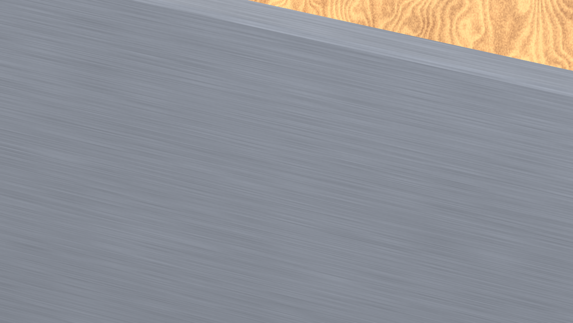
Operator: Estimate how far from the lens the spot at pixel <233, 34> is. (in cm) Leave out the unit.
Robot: 29.1
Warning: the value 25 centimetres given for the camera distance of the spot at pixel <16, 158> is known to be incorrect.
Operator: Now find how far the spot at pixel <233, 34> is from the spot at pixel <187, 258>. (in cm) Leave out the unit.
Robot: 9.5
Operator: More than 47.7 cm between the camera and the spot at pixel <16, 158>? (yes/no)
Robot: No
